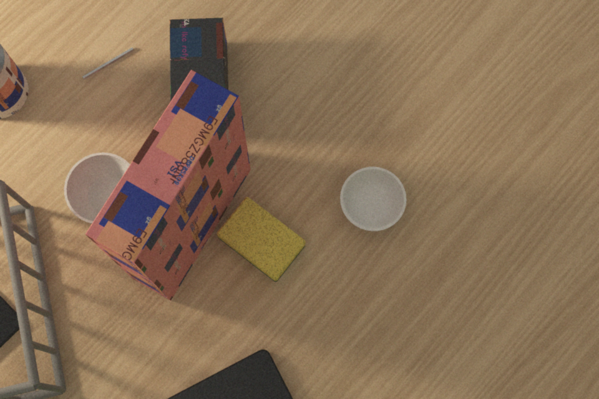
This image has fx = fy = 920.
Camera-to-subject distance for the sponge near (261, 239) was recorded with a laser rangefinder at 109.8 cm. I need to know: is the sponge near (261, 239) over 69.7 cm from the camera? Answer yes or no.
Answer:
yes
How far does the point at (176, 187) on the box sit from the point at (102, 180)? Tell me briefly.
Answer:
It comes to 30.1 cm.
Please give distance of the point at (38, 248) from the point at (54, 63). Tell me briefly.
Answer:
Straight line: 24.3 cm.
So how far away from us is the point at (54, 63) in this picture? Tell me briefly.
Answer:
117.6 cm.
